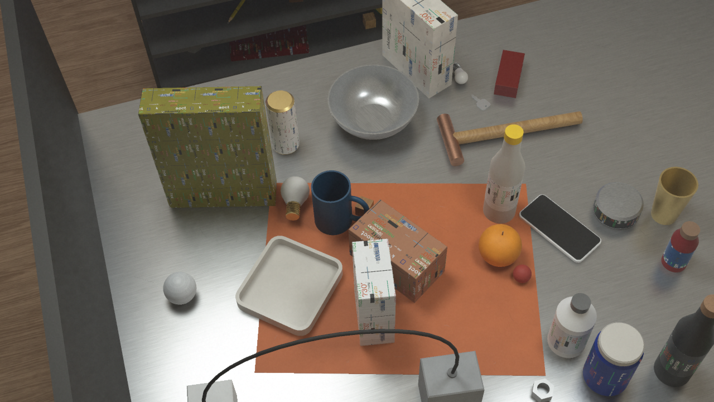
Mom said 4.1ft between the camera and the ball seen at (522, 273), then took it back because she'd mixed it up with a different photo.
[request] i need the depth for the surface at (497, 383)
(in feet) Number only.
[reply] 4.9
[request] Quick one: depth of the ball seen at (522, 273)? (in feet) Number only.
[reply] 5.2
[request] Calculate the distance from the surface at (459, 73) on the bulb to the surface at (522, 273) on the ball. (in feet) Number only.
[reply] 1.6
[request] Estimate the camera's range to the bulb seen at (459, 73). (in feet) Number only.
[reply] 6.1
